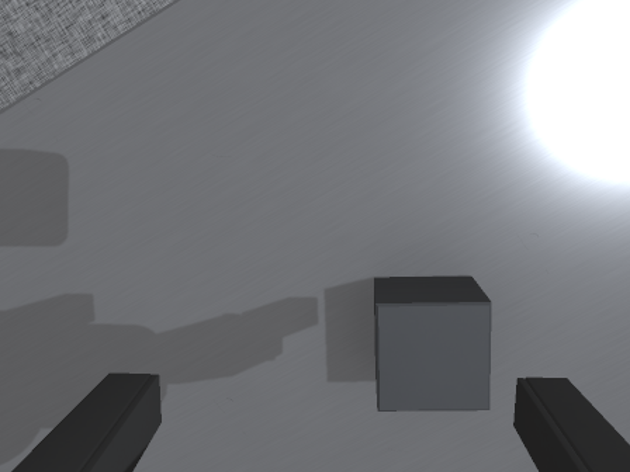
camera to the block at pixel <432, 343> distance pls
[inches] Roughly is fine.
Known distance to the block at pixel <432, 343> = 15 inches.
15 inches.
